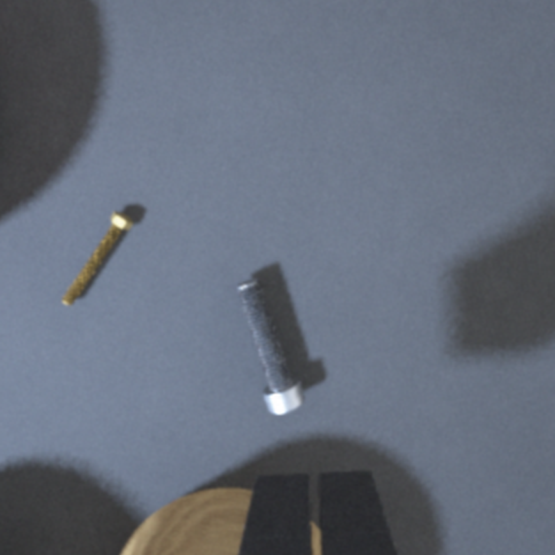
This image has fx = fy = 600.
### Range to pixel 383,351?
15.4cm

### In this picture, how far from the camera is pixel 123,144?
14.6cm

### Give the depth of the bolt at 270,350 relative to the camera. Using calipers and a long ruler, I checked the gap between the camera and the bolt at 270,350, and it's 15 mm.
About 14.7cm, going by the photo. Is 15 mm a typo?

